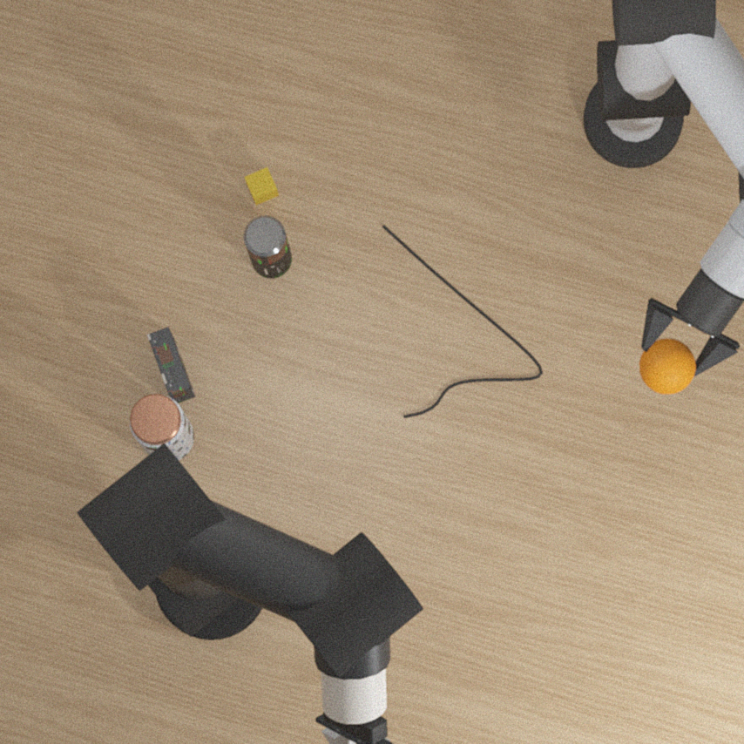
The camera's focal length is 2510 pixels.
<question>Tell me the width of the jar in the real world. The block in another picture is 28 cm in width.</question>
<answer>about 6 cm</answer>
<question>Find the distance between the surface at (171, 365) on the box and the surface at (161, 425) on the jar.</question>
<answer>about 12 cm</answer>
